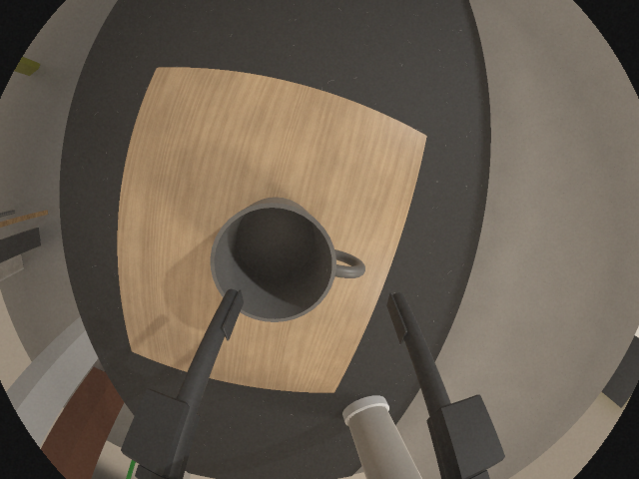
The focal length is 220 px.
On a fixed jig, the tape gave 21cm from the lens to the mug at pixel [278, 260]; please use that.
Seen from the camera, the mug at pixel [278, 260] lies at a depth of 21cm.
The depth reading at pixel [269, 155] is 19cm.
